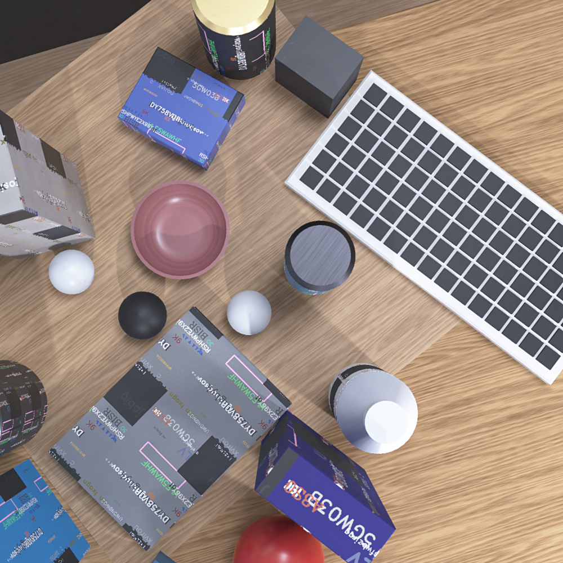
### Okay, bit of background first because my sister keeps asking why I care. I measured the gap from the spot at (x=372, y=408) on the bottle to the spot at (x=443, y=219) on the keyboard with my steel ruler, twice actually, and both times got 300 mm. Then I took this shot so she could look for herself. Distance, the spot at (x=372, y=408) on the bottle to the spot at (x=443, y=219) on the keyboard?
300 mm

